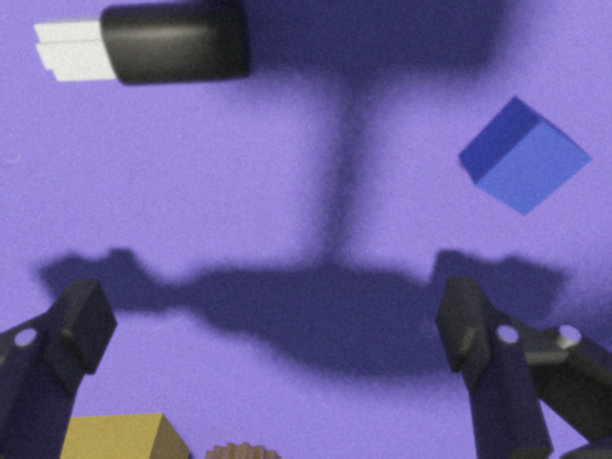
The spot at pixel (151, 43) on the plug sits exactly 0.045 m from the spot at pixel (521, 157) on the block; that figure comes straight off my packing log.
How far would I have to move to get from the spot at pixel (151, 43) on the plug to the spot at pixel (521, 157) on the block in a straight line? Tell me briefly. That's given as 0.045 m.
